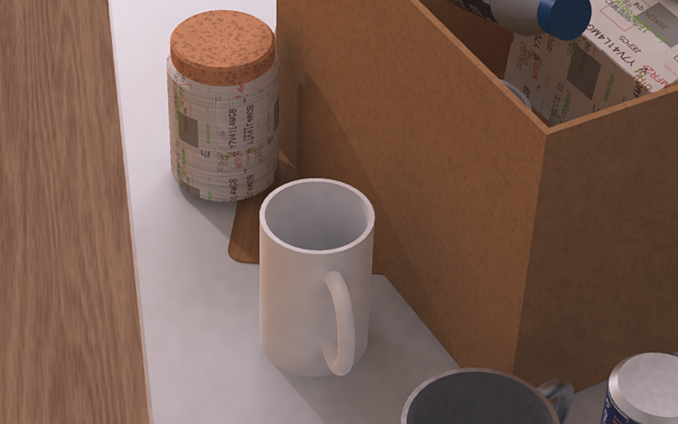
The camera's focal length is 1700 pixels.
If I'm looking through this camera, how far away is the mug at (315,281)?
99.4 cm

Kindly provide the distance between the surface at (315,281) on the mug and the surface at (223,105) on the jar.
16.7 cm

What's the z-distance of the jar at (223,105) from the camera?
110.5 cm

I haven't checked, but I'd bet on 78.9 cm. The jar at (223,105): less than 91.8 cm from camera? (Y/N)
N

